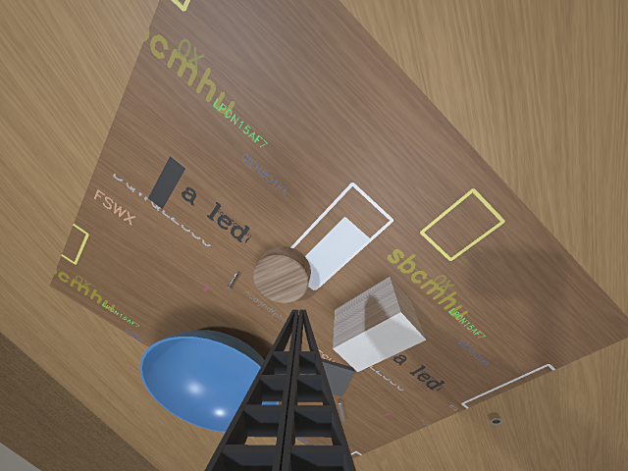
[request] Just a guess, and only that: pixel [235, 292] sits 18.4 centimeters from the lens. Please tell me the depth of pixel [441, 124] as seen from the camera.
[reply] 18 centimeters
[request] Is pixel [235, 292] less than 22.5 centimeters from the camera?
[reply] no
